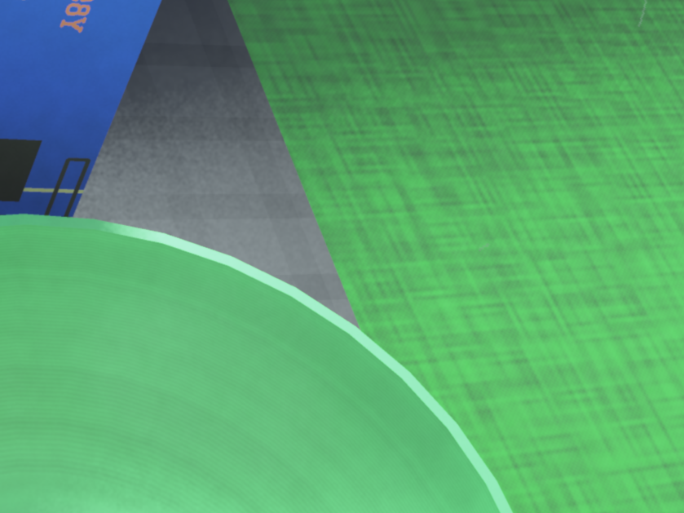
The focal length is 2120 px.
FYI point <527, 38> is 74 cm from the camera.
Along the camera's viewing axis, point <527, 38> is 74 cm out.
